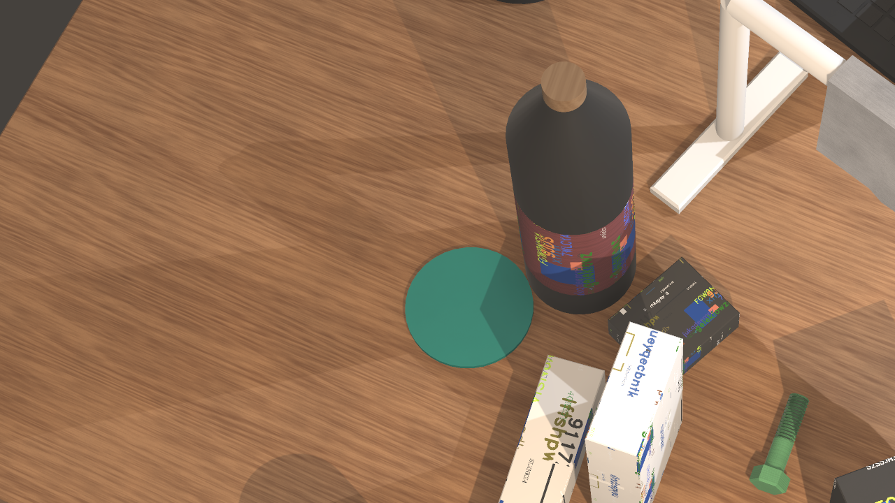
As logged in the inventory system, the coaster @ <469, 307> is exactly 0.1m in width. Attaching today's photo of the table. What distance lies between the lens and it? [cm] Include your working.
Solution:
True size = 10.0 cm (given)
Opposite edges: (405, 307), (533, 307)
Apparent size = 533 - 405 = 128 px
Focal length ~ 2310 px
Distance = focal length * true size / apparent size = 2310 * 10.0 / 128 = 180.5 cm
